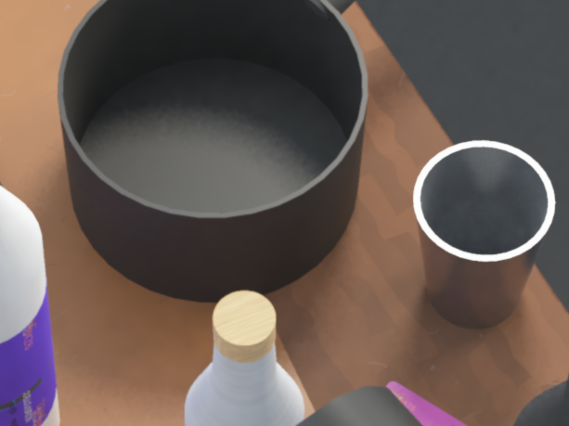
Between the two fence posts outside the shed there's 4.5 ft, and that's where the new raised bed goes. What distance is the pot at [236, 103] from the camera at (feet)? 6.4 ft, roughly.
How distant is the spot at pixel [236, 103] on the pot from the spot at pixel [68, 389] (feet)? About 0.7 ft.
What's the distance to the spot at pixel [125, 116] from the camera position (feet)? I'd estimate 6.4 ft.
